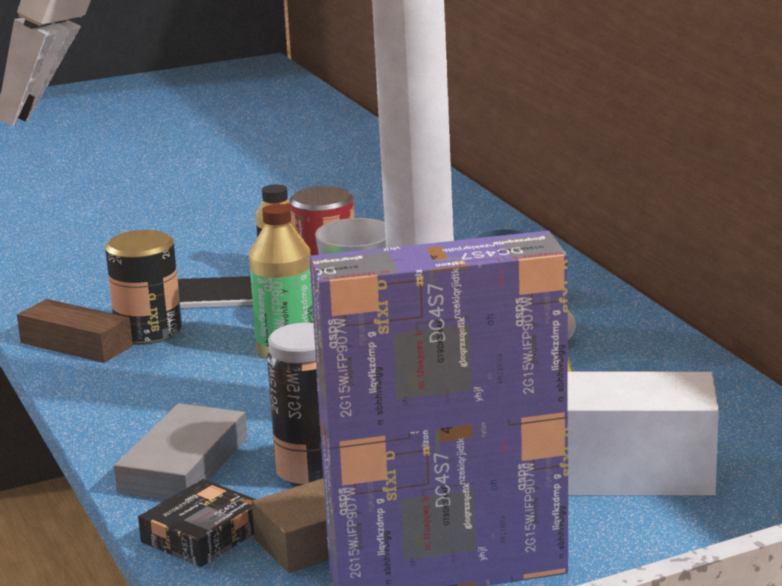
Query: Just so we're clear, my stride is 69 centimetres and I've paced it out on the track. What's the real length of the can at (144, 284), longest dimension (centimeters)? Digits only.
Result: 12
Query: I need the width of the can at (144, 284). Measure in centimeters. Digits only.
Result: 7
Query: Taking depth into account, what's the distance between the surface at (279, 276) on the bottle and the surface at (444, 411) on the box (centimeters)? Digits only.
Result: 50
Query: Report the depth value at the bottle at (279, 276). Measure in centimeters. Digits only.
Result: 186
